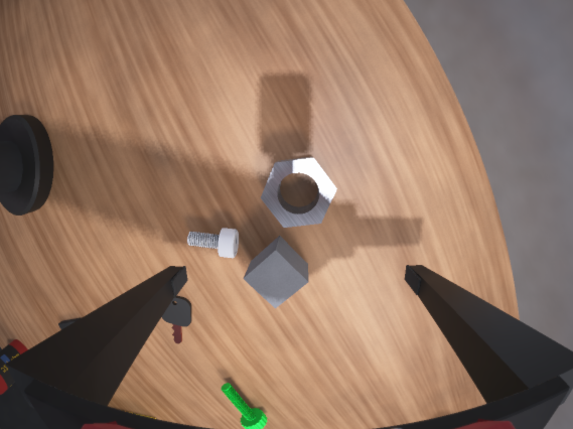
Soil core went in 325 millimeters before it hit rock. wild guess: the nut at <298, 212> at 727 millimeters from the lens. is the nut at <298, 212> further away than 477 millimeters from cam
nope

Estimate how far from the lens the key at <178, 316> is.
It's about 215 millimeters away.

